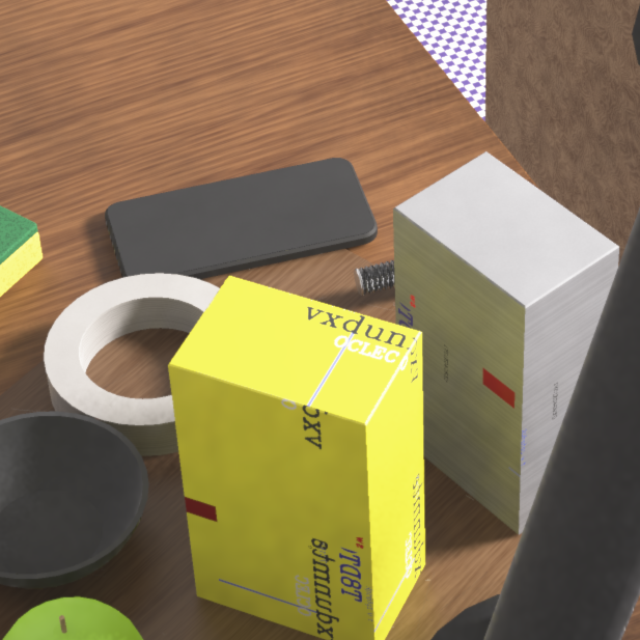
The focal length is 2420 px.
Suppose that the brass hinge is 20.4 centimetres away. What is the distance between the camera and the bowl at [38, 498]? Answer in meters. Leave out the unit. 1.25
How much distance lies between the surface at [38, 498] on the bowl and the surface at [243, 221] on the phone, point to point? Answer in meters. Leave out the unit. 0.225
